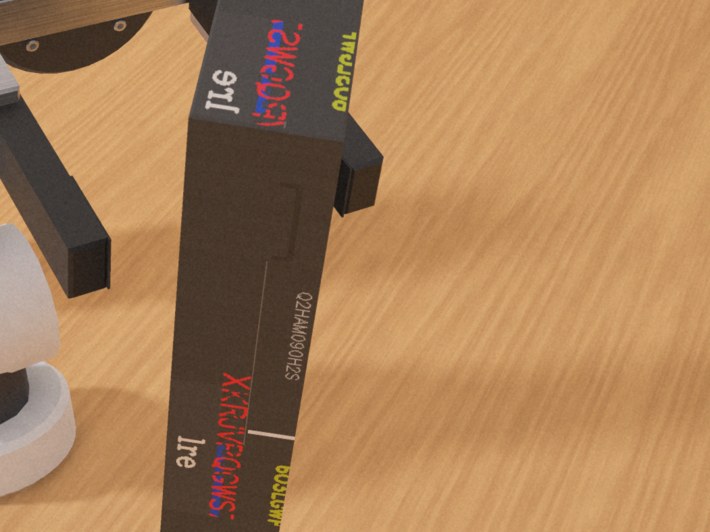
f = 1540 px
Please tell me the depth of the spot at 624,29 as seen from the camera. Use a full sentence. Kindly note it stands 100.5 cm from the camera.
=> The camera depth at the spot at 624,29 is 100.5 cm.
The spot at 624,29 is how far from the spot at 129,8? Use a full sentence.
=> Going straight from the spot at 129,8 to the spot at 624,29 covers 65.7 cm.
